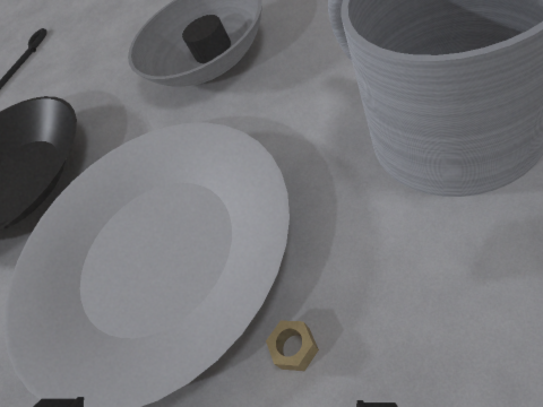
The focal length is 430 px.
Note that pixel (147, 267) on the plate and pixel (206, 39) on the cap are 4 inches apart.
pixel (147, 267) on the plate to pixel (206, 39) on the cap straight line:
4 inches
